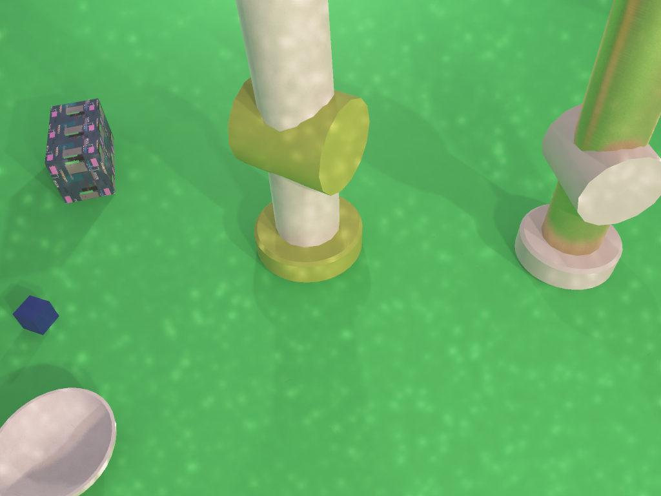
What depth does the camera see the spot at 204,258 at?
67.3 centimetres

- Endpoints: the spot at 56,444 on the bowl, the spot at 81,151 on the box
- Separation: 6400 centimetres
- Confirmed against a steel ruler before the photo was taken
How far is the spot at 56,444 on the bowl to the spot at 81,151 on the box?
6400 centimetres can't be right. It looks like about 37 centimetres.

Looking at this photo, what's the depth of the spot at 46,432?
52.1 centimetres

